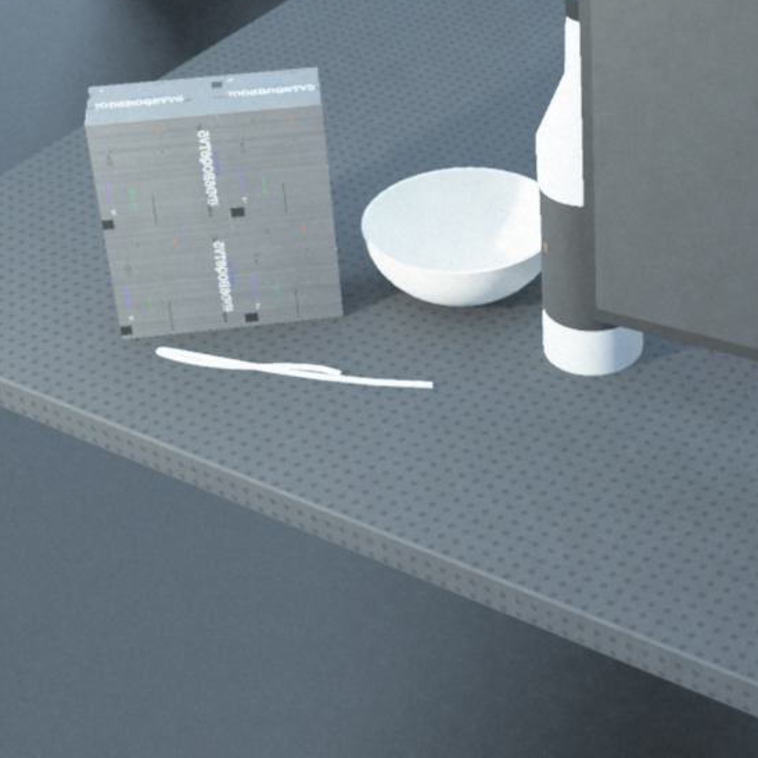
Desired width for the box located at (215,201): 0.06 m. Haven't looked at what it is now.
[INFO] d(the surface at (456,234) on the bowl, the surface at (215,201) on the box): 0.23 m
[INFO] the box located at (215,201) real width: 0.17 m
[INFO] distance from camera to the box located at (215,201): 1.49 m
